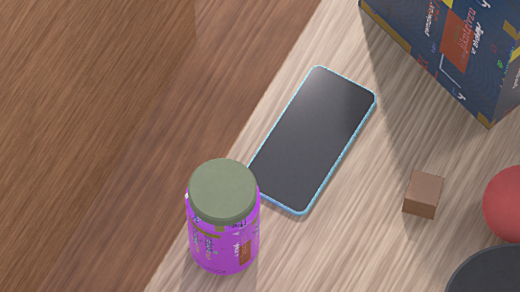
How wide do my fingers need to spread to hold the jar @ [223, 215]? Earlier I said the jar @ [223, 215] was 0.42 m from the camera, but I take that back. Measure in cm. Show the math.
Depth ≈ 144.6 cm
Edges: (187, 216), (259, 216)
Apparent size = 259 − 187 = 72 px
Focal length ≈ 1590 px
Physical size = depth × apparent size ÷ focal length = 144.6 × 72 ÷ 1590 = 6.5 cm
